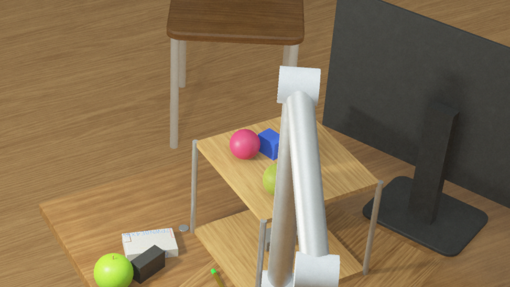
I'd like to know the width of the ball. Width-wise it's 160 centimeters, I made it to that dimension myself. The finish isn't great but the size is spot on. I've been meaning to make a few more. Roughly 5 centimeters. The 160 centimeters figure must have the wrong number or unit.
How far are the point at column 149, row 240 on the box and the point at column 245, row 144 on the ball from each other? 31 centimeters
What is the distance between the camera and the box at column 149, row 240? 207 centimeters
